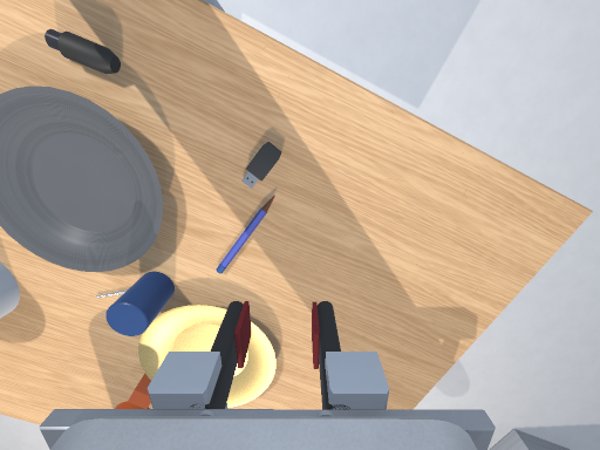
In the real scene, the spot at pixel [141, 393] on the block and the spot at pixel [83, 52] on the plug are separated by 36.3 cm, point to point.
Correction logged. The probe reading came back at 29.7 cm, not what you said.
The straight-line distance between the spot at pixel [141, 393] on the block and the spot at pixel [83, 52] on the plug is 29.7 cm.
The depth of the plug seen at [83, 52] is 16.5 cm.
